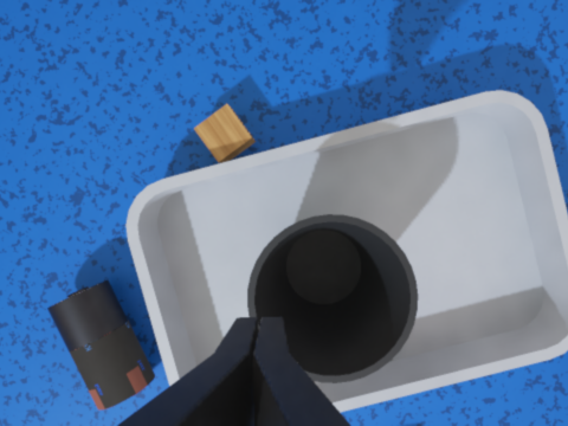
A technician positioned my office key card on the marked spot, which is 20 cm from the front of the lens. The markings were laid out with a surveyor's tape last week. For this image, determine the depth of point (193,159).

About 27 cm

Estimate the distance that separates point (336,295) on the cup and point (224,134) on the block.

About 11 cm

